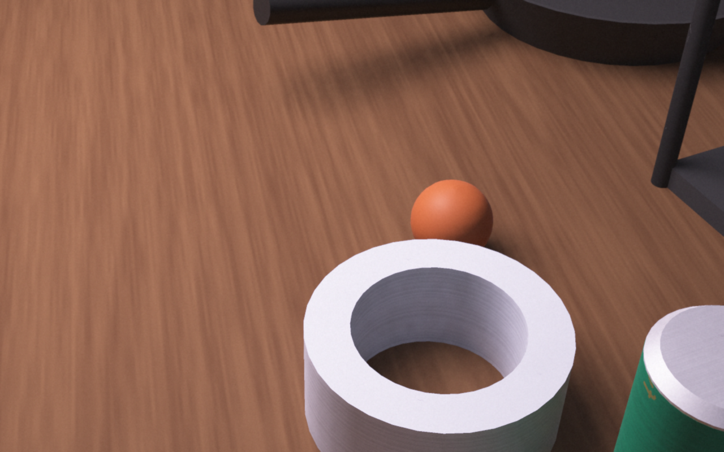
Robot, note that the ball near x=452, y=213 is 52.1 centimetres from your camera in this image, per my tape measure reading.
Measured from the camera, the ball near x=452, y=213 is 52.1 centimetres away.
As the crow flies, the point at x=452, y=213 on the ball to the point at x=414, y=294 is 5.7 centimetres.
